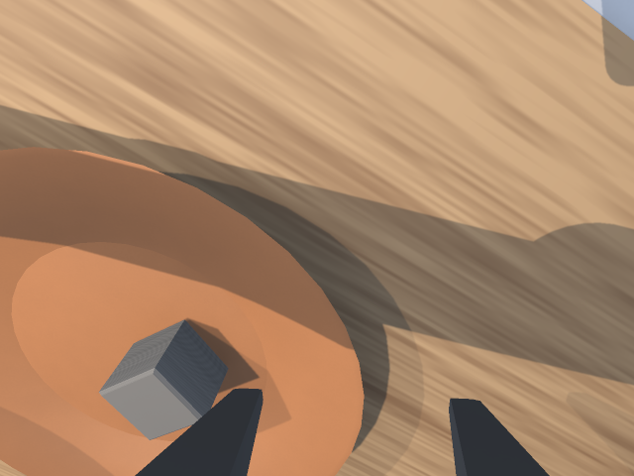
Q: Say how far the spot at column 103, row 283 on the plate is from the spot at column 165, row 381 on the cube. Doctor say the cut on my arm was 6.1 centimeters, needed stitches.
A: 5.5 centimeters
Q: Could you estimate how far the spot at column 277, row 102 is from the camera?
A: 16.6 centimeters
